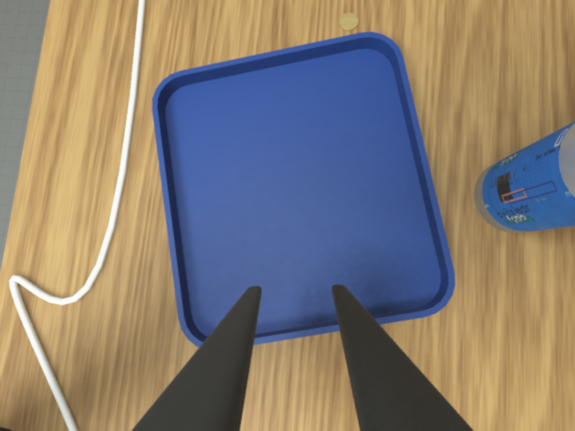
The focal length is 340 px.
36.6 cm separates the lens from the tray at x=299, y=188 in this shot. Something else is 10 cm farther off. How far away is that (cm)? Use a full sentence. It works out to 46.6 cm.
